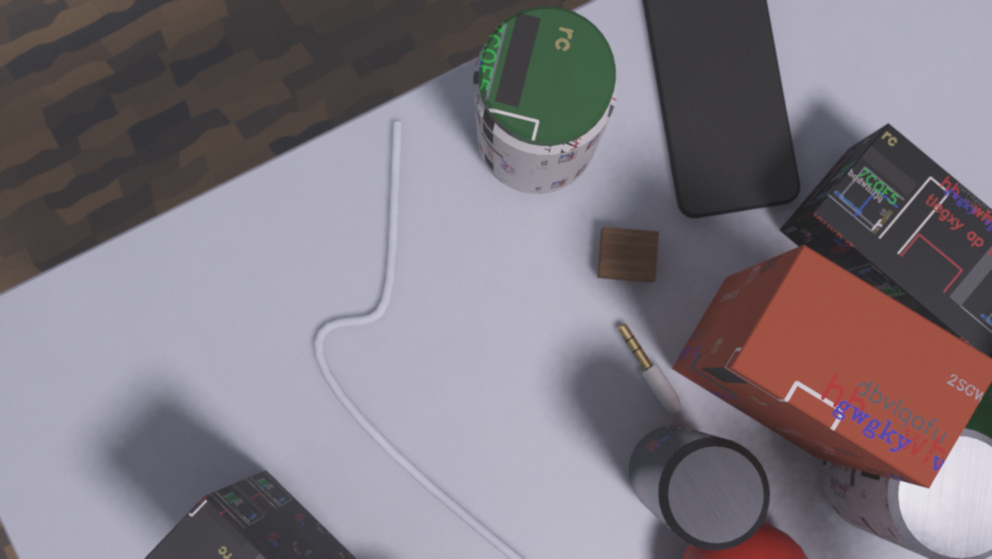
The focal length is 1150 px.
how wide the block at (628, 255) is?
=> 3.4 cm
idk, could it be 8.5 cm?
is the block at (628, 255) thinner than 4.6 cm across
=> yep
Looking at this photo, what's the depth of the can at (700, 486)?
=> 54.4 cm
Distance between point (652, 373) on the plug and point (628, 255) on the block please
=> 7 cm
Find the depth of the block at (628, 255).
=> 66.9 cm
